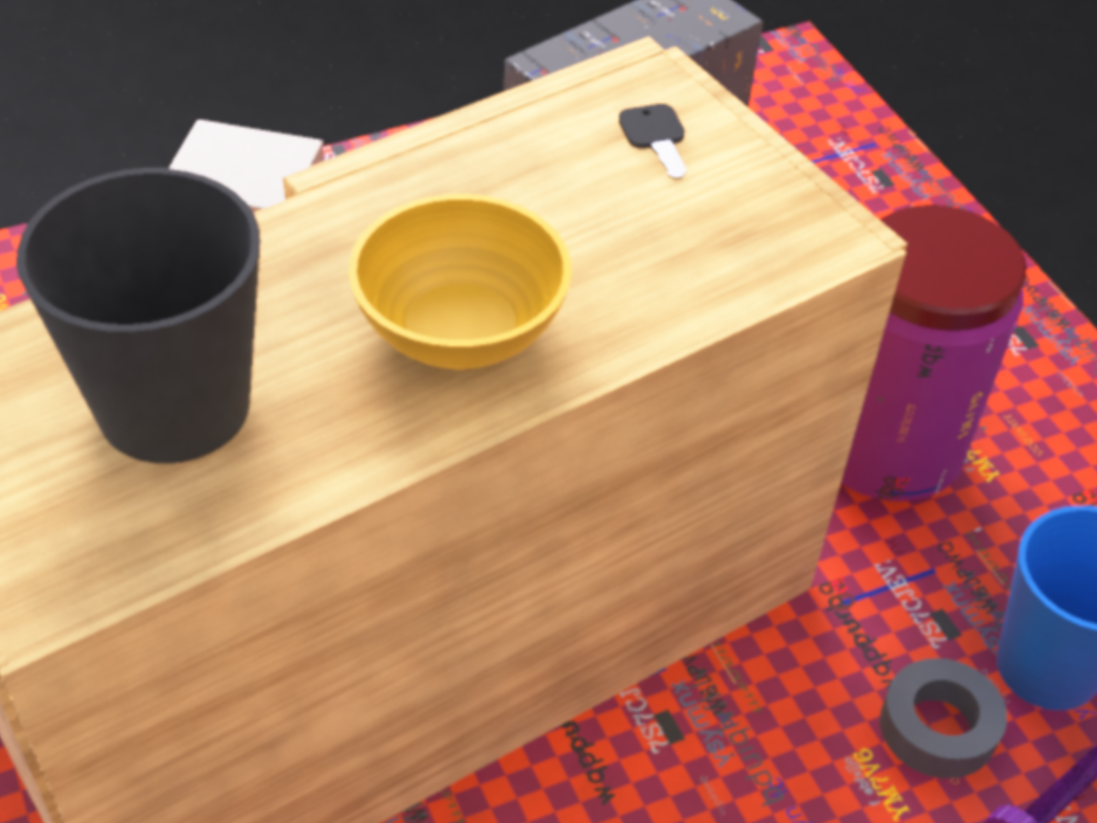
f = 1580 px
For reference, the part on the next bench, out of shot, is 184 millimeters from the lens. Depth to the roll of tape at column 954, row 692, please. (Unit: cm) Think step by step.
Real size ≈ 5.7 cm
Opposite edges: (887, 690), (996, 745)
Size in the image = √((996 − 887)² + (745 − 690)²) = 122 px
Depth = focal length × real size / size in the image = 1580 × 5.7 / 122 = 73.8 cm
